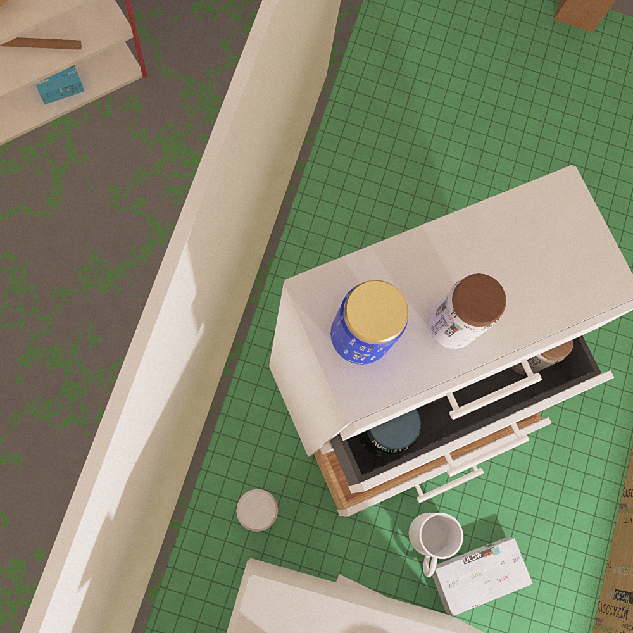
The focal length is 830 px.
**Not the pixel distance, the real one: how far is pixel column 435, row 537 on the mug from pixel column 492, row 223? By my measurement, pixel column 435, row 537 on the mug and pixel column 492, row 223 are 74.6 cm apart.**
I'll go with the given 74.6 cm.

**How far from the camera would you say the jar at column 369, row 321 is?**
That's 91 cm.

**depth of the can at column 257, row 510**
It's 147.6 cm away.

